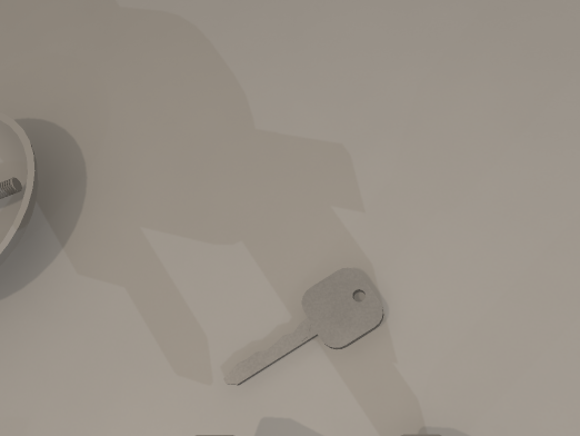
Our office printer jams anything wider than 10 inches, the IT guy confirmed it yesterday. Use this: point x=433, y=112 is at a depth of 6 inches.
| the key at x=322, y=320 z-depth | 5.2 inches. |
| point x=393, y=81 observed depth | 6.3 inches. |
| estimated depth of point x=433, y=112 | 6 inches. |
